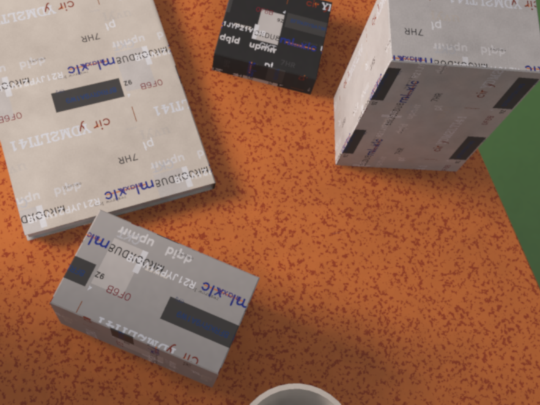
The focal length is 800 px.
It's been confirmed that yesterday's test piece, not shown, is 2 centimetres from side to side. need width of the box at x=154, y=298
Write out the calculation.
Distance ≈ 52.1 cm
Opposite edges: (71, 262), (235, 332)
Size in pixels = √((235 − 71)² + (332 − 262)²) = 178 px
Physical size = distance × size in pixels / focal length = 52.1 × 178 / 800 = 11.6 cm
